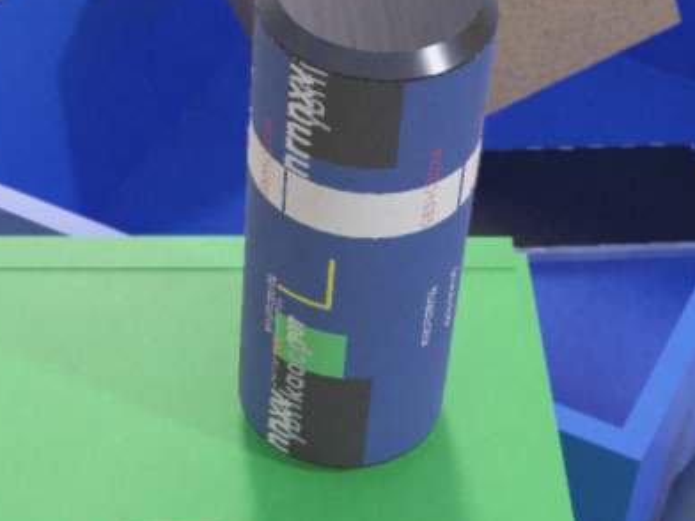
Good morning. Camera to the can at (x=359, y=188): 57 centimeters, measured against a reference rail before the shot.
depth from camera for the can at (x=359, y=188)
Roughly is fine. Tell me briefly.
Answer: Relative to the camera, the can at (x=359, y=188) sits at a depth of 57 centimeters.
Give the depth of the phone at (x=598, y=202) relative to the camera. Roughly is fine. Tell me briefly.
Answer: The distance from the camera to the phone at (x=598, y=202) is 119 centimeters.
